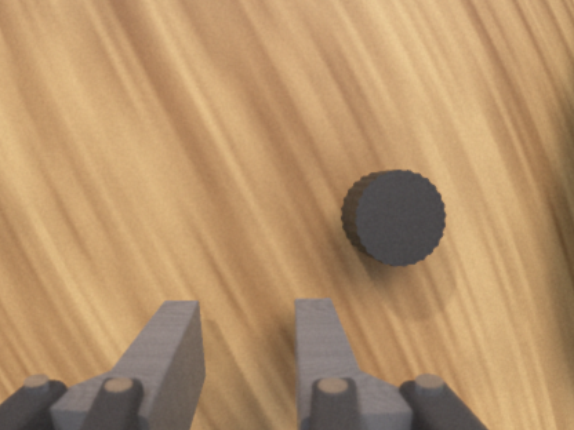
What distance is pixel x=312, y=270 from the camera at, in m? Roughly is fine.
0.12 meters

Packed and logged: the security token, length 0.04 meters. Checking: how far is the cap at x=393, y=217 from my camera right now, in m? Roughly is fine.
0.11 meters

